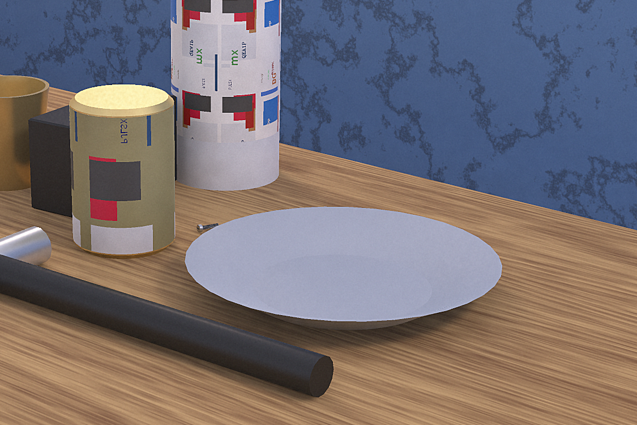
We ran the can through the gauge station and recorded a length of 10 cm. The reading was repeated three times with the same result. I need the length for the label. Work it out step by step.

Physical size ≈ 10.0 cm (your figure)
No estimate is needed, so the answer is 10.0 cm.
